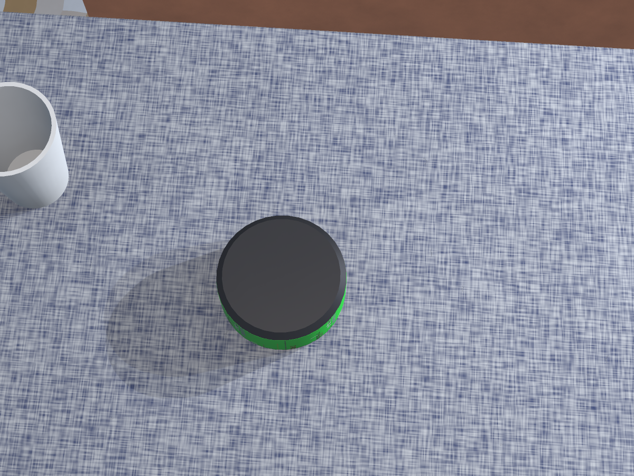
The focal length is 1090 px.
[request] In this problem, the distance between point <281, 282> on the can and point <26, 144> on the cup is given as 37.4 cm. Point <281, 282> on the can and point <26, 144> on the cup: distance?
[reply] 37.4 cm
